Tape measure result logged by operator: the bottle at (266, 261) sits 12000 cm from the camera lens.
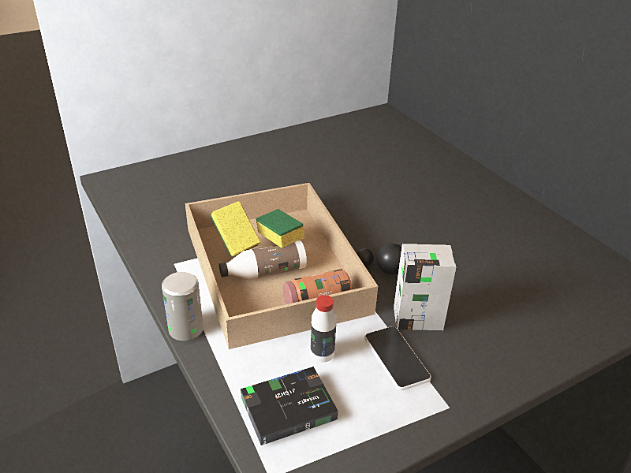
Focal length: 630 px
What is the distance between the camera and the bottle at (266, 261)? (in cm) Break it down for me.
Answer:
12000 cm can't be right, so I'll go by the picture.
Actual size ≈ 18.1 cm
Endpoints: (220, 270), (305, 253)
Size in pixels = √((305 − 220)² + (270 − 253)²) = 87 px
Distance = focal length × actual size ÷ size in pixels = 630 × 18.1 ÷ 87 = 131.1 cm
